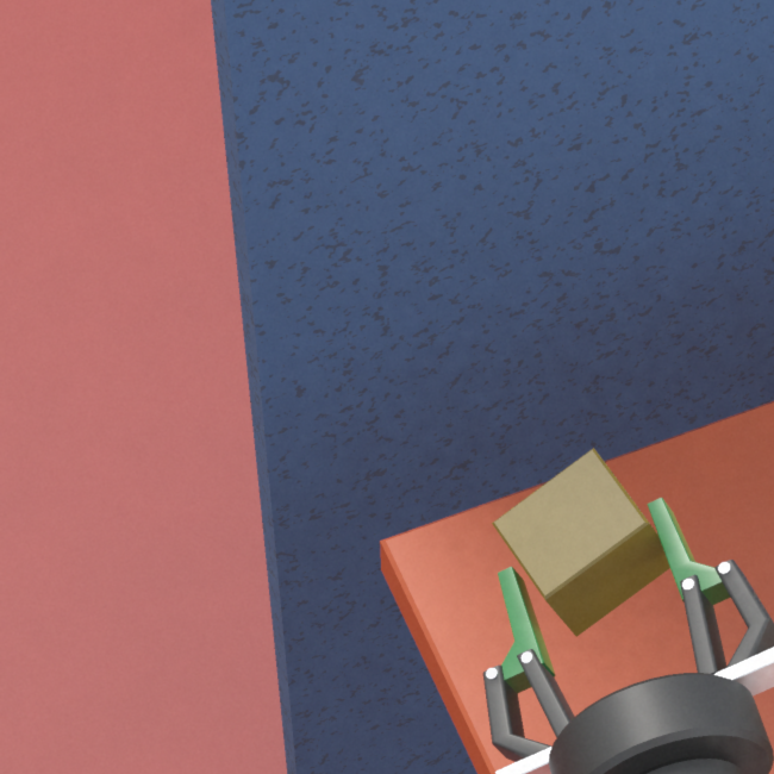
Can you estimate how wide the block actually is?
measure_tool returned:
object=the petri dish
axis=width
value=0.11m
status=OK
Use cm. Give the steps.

Depth ≈ 128.4 cm
Edge pixels: (532, 581), (636, 504)
Apparent size = √((636 − 532)² + (581 − 504)²) = 129 px
Focal length ≈ 3360 px
Actual size = depth × apparent size ÷ focal length = 128.4 × 129 ÷ 3360 = 4.9 cm
